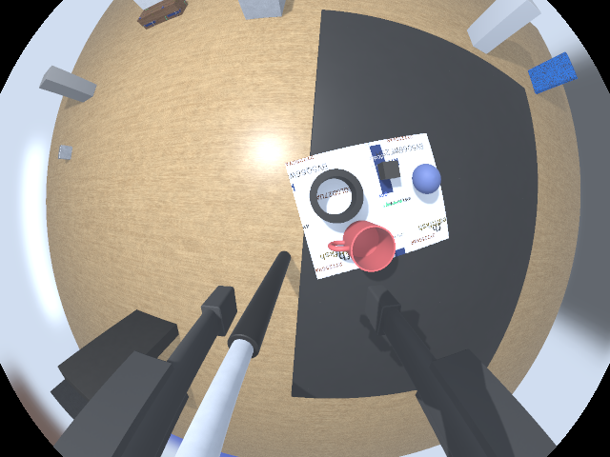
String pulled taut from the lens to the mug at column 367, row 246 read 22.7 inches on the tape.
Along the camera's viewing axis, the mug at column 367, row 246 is 22.7 inches out.
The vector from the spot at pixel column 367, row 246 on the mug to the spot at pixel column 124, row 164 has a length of 107.3 inches.
